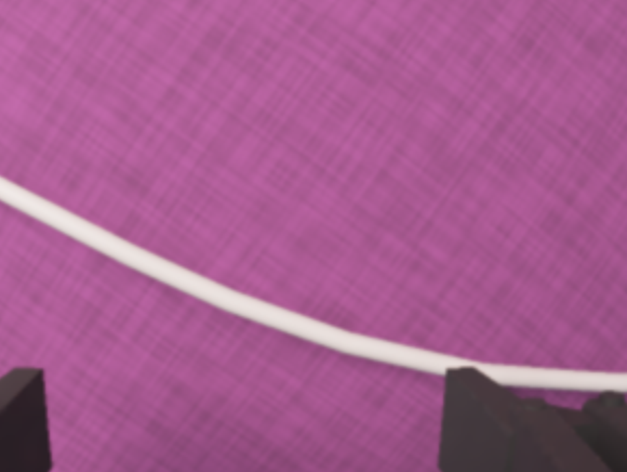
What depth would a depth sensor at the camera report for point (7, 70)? Approximately 14.5 cm.
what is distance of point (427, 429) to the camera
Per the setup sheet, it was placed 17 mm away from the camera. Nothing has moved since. About 16.6 cm, going by the photo. Is 17 mm a typo?
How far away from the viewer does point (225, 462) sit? Approximately 16.4 cm.
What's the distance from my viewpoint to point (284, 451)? That's 16.5 cm.
